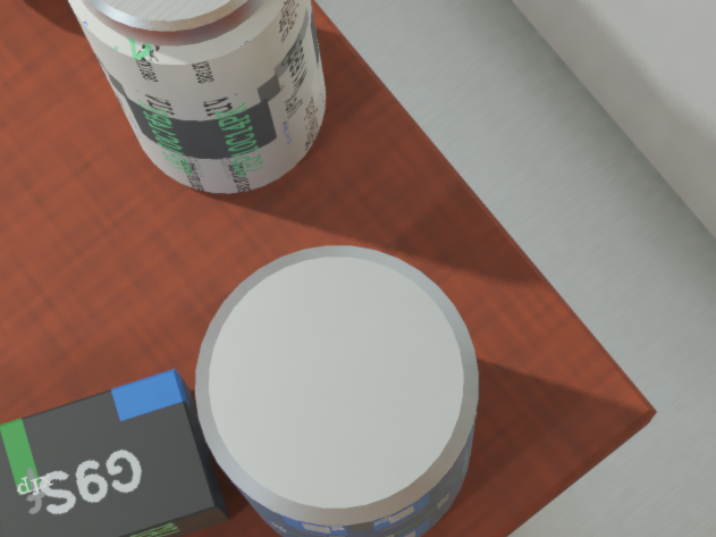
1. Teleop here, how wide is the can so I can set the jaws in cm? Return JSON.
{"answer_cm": 7.3}
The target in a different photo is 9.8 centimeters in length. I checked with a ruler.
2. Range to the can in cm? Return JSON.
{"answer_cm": 51.2}
